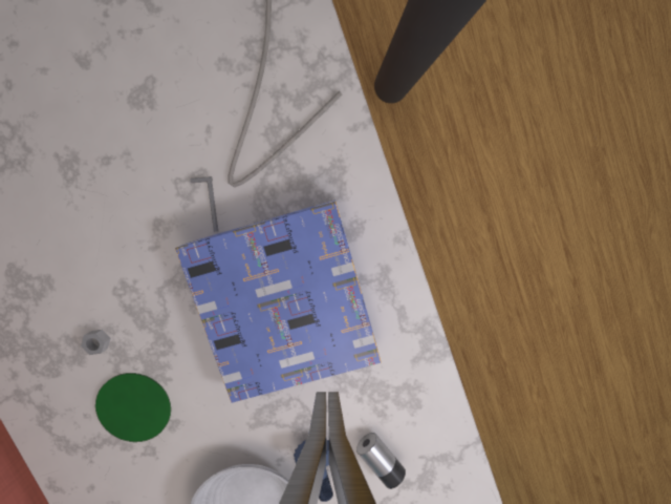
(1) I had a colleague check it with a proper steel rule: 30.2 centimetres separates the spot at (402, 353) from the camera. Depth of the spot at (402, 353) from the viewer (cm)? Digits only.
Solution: 30.2
